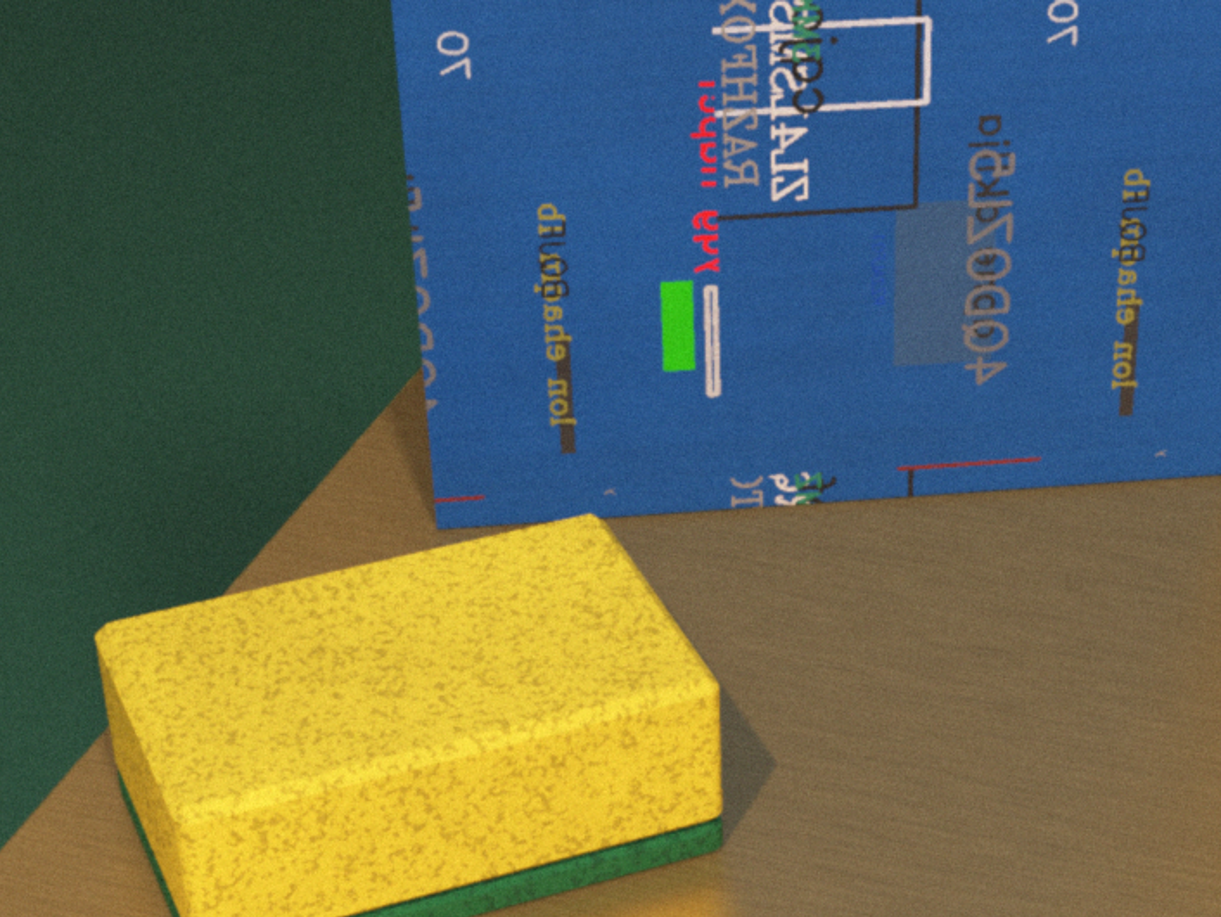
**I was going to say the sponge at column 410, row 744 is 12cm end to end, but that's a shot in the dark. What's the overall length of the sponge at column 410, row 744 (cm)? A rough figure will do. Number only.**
10

